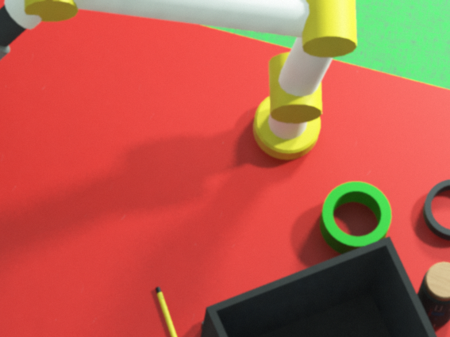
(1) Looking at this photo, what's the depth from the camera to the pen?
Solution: Approximately 5.01 meters
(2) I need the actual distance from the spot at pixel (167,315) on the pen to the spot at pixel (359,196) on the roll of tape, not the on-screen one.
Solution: Approximately 0.36 meters
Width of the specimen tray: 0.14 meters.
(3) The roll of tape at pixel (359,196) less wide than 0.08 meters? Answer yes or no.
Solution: No
